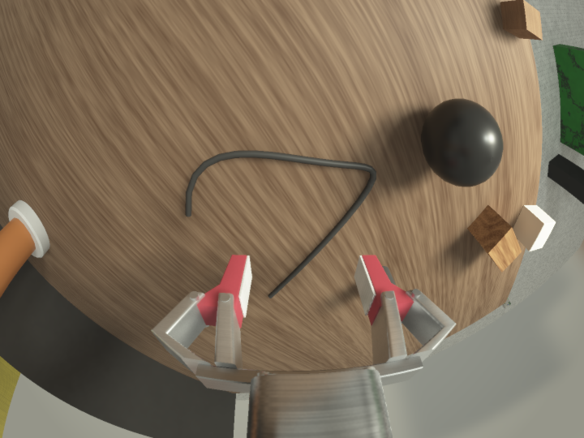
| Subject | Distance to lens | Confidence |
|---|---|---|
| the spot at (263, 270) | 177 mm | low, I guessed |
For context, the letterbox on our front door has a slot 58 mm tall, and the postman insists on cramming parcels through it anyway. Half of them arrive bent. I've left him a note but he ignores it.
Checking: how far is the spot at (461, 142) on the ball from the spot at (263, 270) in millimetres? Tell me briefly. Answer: Estimated: 193 mm.
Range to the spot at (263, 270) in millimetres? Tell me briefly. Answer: Estimated at 215 mm.
